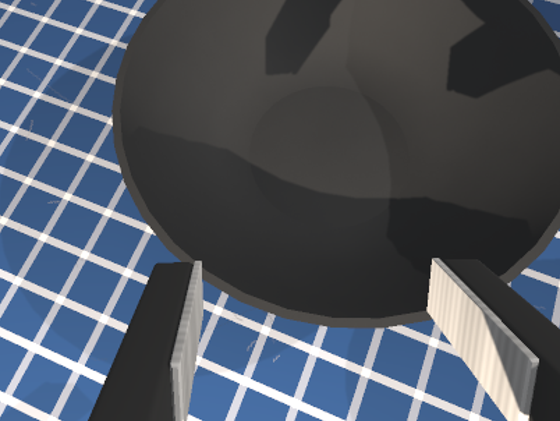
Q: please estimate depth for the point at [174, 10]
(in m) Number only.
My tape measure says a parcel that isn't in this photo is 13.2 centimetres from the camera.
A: 0.204
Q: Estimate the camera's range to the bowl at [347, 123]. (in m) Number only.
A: 0.233
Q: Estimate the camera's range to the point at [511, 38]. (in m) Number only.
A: 0.207
